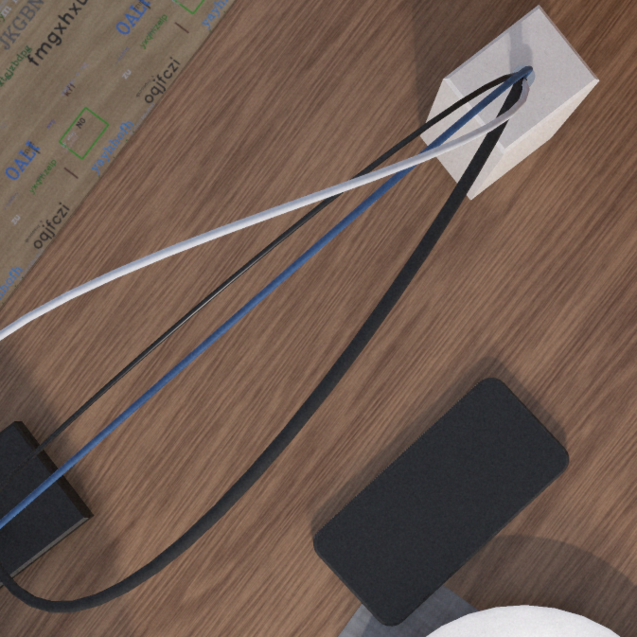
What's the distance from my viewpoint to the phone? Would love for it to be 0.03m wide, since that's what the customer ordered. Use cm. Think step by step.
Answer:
Real span ~ 7.6 cm
Opposite edges: (399, 456), (483, 547)
Apparent span = sqrt((483 - 399)**2 + (547 - 456)**2) = 124 px
Focal length ~ 1350 px
Distance = focal length * real span / apparent span = 1350 * 7.6 / 124 = 82.7 cm
